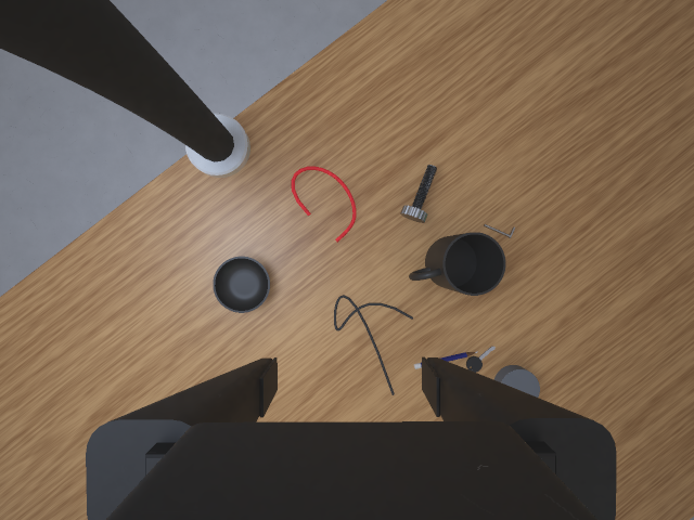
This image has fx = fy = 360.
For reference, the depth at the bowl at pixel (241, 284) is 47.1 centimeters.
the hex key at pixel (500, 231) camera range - 48.1 centimeters
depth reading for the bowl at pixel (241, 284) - 47.1 centimeters
